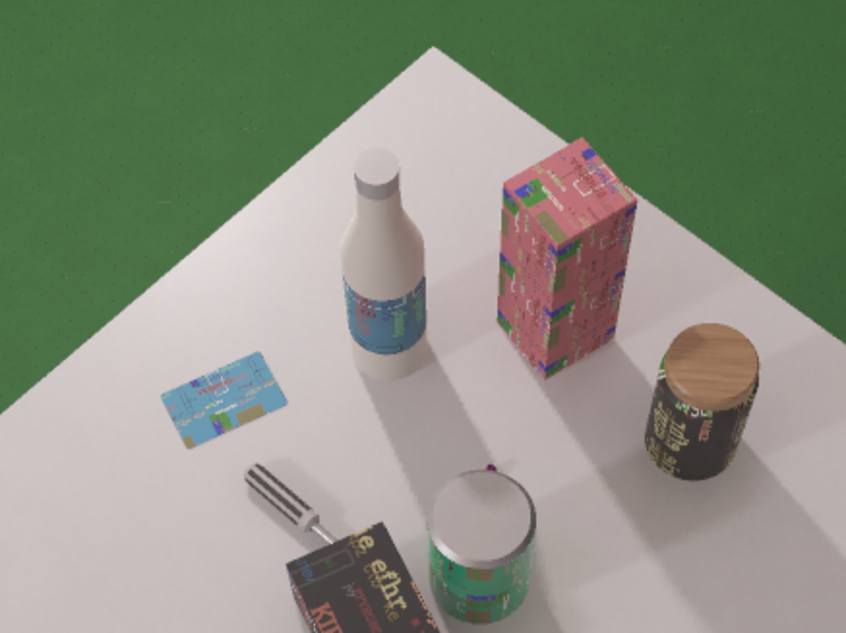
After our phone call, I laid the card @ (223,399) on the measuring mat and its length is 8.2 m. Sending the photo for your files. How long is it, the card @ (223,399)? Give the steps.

8.2 m can't be right, so I'll go by the picture.
Distance ≈ 126.4 cm
Opposite edges: (175, 421), (272, 377)
Span in the image = √((272 − 175)² + (421 − 377)²) = 107 px
Focal length ≈ 1630 px
Real span = distance × span in the image ÷ focal length = 126.4 × 107 ÷ 1630 = 8.3 cm
